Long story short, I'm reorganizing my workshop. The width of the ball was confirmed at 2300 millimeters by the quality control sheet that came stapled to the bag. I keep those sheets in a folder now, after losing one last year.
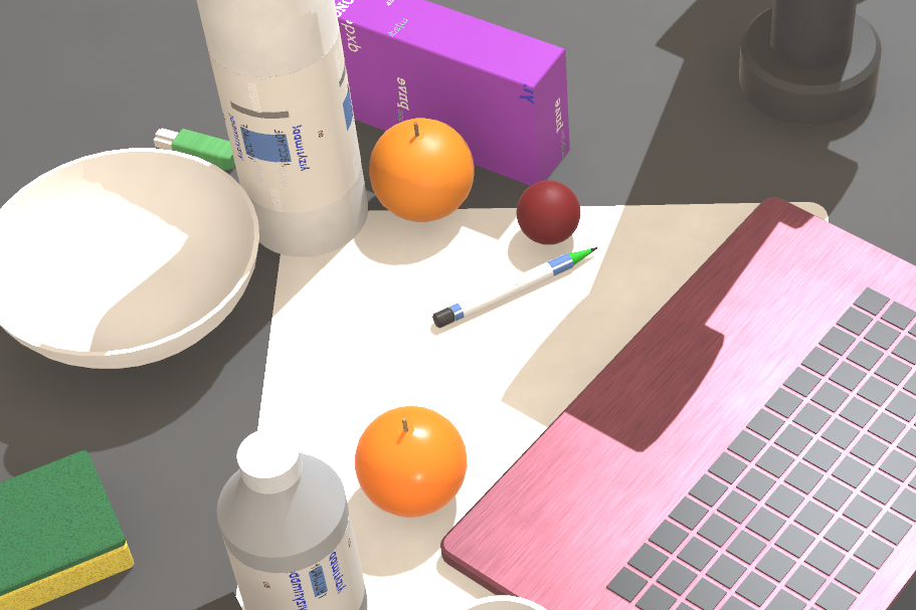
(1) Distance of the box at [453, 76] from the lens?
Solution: 1176 millimeters.
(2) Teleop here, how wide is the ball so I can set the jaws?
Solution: I think there's been a mix-up: it looks like 38 millimeters, not 2300 millimeters.
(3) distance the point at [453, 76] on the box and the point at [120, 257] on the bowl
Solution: 237 millimeters.
